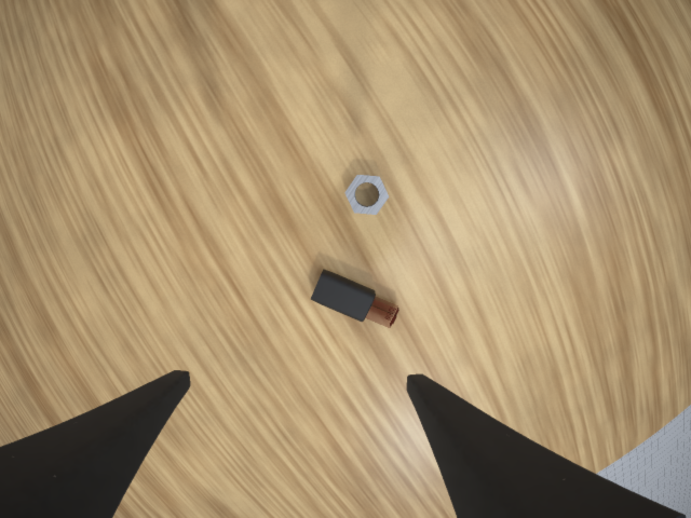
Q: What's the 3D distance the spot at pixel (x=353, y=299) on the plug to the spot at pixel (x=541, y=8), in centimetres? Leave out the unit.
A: 20
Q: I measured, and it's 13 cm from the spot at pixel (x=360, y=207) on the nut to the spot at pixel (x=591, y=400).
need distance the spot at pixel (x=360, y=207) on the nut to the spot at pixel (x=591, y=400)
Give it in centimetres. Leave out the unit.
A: 13
